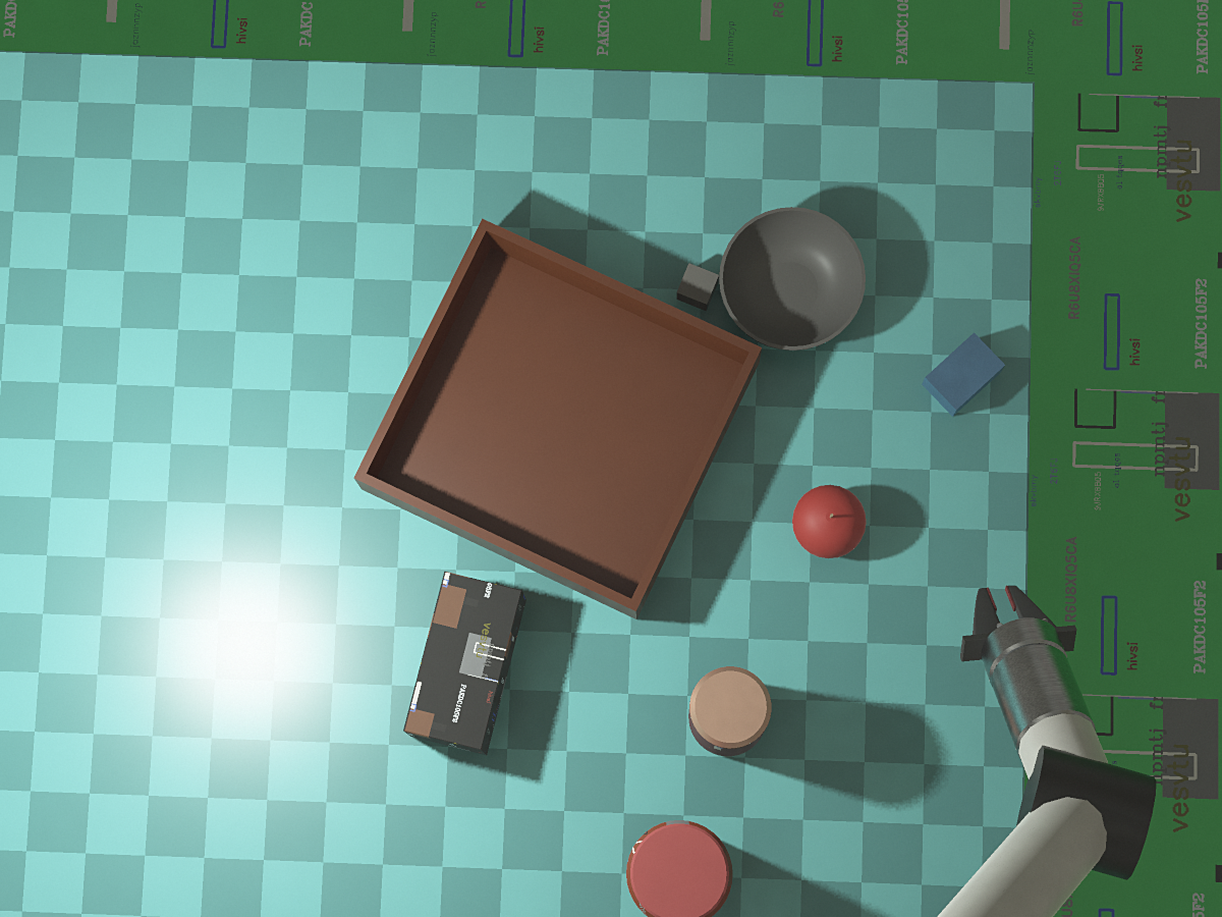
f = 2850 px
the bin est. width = 0.9 feet
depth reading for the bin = 8.1 feet
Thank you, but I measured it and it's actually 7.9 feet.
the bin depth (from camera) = 7.9 feet
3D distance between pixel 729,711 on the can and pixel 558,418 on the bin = 1 foot
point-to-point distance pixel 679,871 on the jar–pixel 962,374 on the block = 1.6 feet
